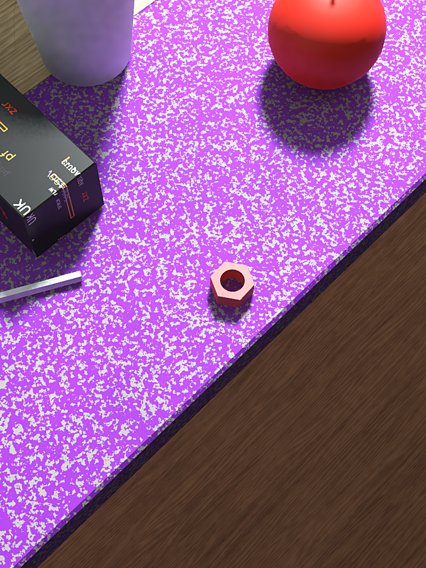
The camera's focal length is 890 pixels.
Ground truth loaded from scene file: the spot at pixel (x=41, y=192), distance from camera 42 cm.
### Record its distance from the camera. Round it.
42 cm

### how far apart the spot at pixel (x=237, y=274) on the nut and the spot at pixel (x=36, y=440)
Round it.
13 cm

